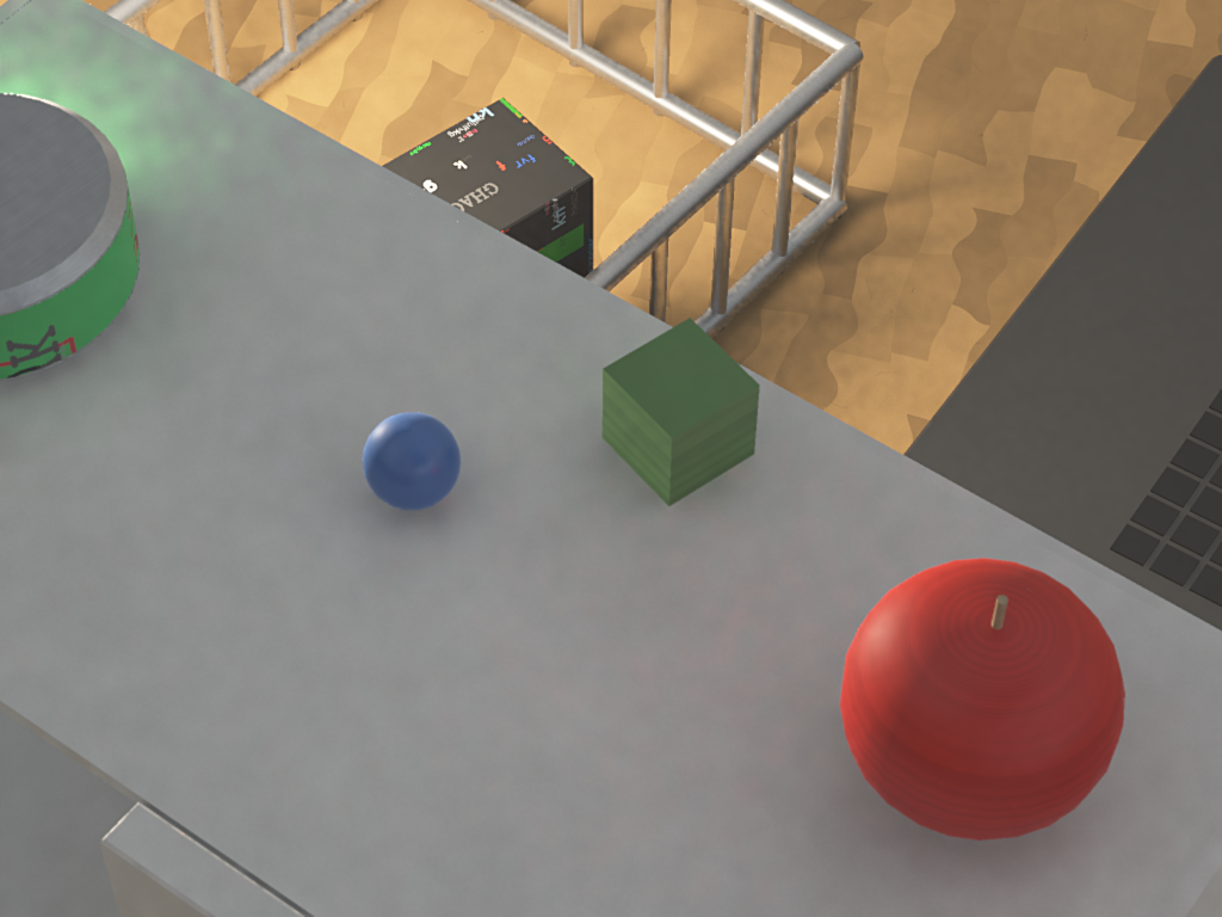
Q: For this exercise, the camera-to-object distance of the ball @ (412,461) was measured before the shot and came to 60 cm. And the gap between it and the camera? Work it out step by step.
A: Distance from the camera ≈ 60.0 cm (your figure)
So the depth is 60.0 cm.
